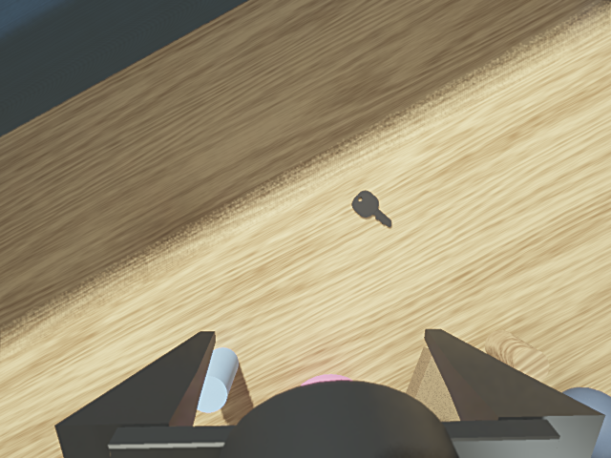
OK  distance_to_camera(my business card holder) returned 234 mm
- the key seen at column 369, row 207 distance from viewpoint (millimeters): 316
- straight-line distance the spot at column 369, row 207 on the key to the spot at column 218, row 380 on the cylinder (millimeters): 186
